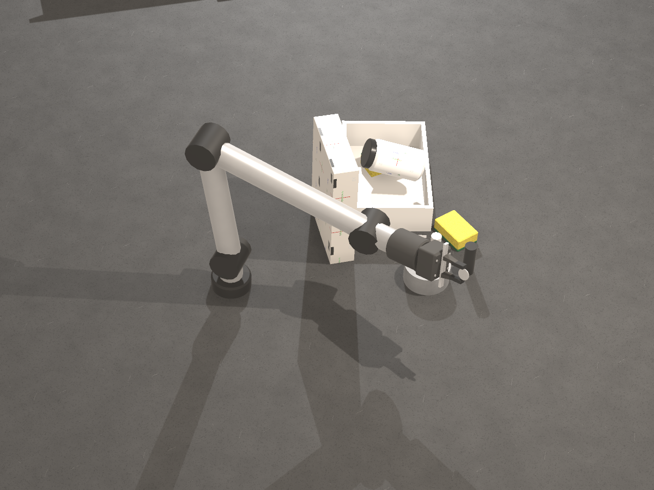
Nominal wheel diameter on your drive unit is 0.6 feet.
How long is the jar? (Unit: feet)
0.5
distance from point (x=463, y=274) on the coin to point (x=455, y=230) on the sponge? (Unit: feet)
1.3
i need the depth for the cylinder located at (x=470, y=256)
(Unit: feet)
10
